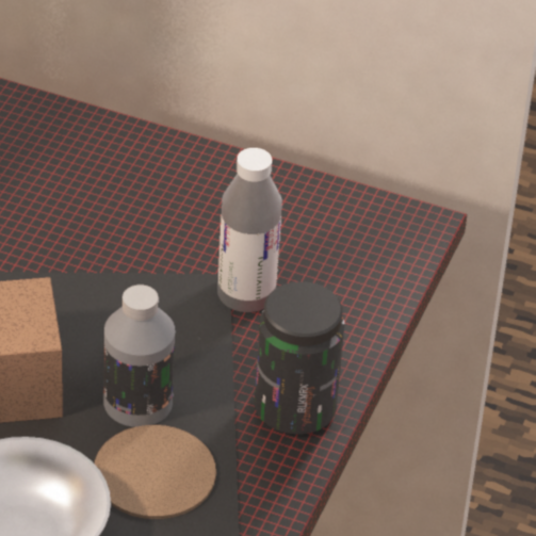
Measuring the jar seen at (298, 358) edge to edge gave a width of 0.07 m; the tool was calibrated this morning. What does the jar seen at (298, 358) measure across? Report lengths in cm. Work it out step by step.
Actual size = 7.0 cm (given)
So the width is 7.0 cm.
